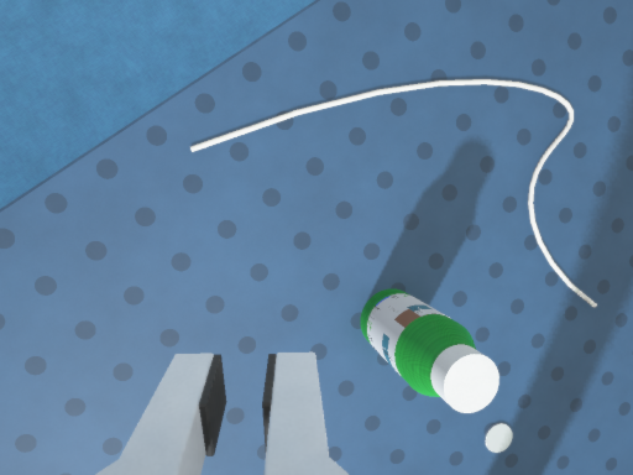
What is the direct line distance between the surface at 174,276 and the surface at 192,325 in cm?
roughly 3.5 cm
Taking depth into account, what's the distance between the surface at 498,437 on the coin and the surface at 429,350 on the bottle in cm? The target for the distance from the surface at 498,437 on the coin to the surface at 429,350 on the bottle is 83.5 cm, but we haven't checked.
I get 17.5 cm.
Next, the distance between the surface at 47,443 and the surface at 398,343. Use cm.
22.7 cm or so.
